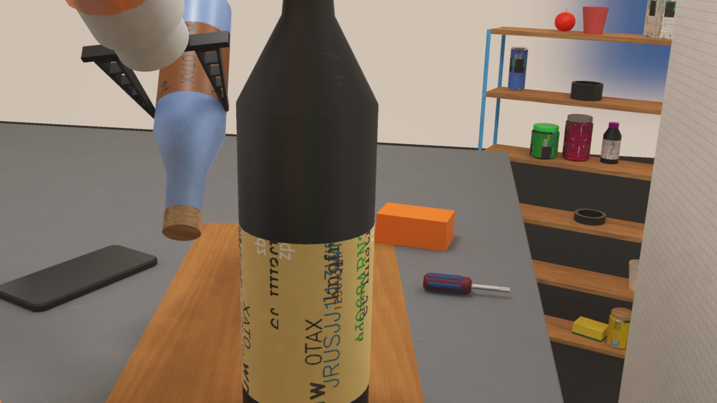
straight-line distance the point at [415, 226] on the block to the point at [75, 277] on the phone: 14.8 in
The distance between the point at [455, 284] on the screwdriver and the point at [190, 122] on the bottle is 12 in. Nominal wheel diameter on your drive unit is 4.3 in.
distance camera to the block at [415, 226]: 33.6 in
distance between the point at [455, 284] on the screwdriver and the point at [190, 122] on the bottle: 12 in
